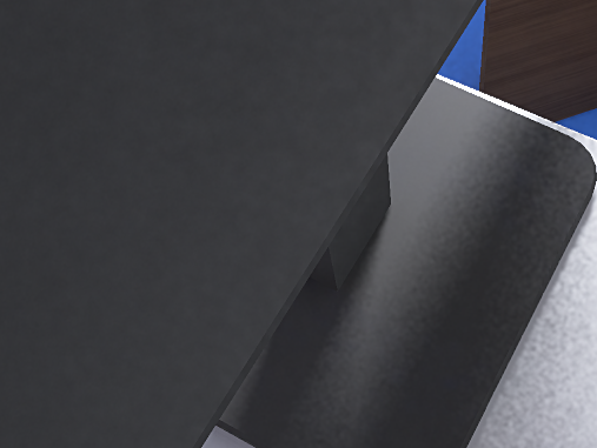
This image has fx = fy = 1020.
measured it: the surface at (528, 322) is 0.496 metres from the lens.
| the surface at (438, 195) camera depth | 0.529 metres |
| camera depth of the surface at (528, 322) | 0.496 metres |
